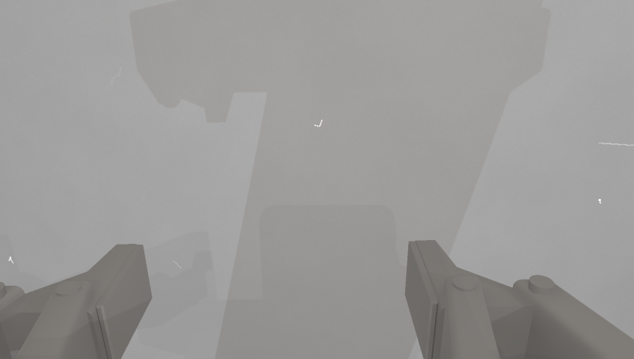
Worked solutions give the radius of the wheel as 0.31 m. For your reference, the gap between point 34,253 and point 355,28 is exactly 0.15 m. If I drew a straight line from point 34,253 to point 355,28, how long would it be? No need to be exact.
0.15 m.
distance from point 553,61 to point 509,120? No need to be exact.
0.02 m.
